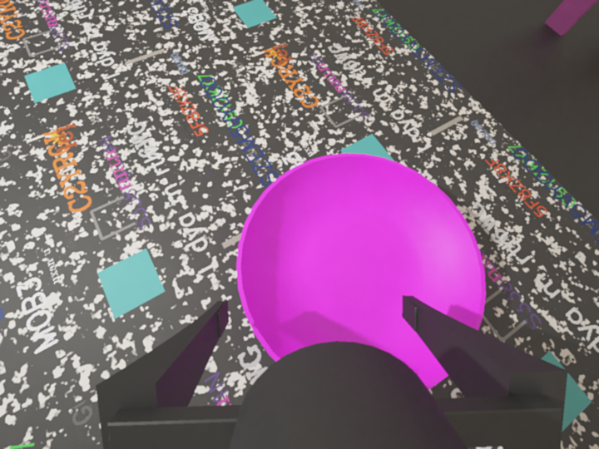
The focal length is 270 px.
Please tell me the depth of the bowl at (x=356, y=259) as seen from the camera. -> Approximately 227 millimetres.
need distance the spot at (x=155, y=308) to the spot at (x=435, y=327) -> Just about 197 millimetres.
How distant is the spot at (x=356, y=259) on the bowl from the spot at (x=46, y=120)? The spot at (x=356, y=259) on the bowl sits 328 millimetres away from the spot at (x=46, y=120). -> It comes to 328 millimetres.
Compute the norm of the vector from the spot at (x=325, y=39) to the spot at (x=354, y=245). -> 258 millimetres
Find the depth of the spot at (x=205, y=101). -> Depth: 280 millimetres.
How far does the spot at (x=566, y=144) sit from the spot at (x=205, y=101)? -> 1970 millimetres
